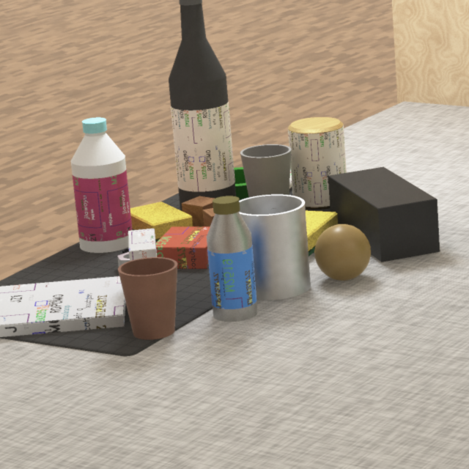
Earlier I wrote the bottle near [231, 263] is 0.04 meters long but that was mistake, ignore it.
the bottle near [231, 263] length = 0.14 meters.
